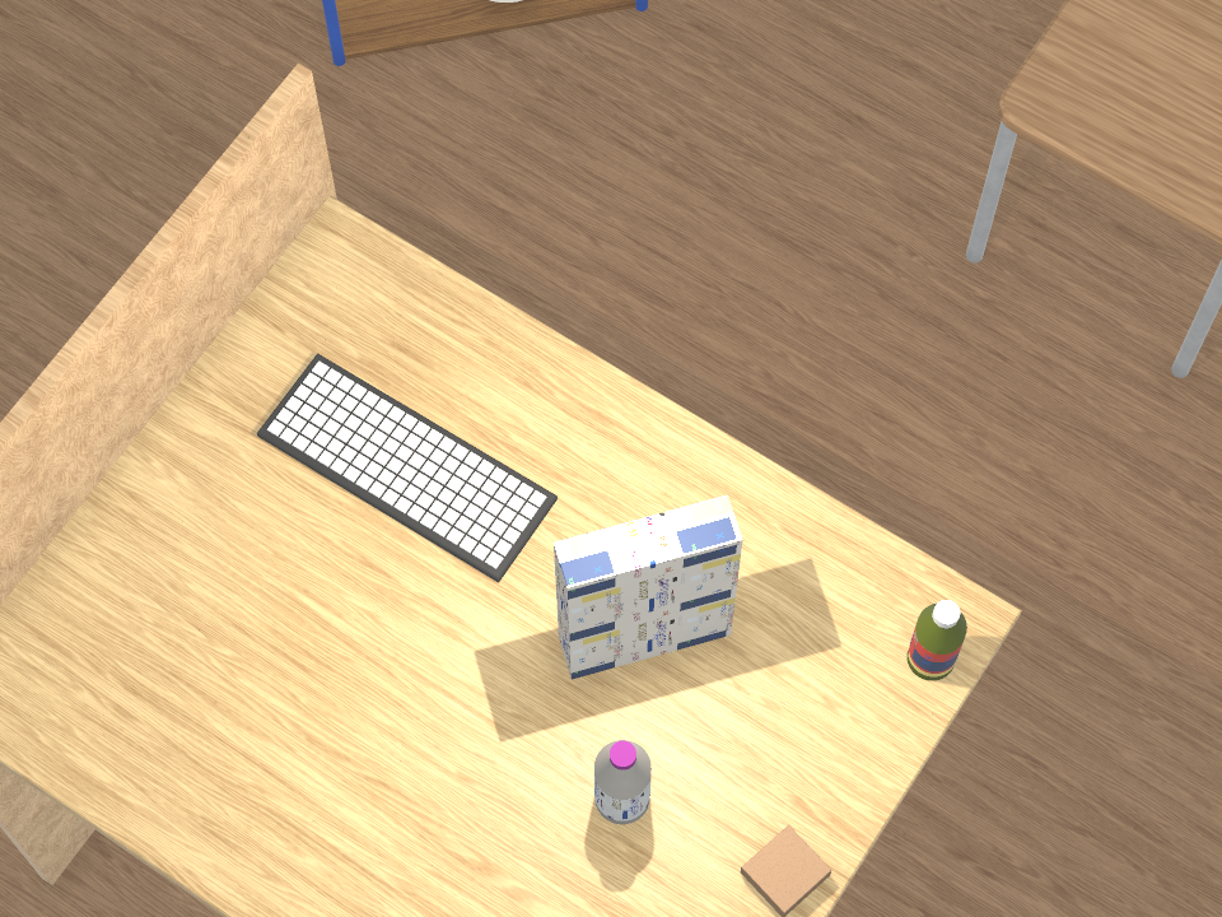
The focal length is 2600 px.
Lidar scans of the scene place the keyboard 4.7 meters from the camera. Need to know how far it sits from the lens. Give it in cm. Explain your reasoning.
Distance: about 470.0 cm (your figure)
No estimate is needed, so the answer is 470.0 cm.
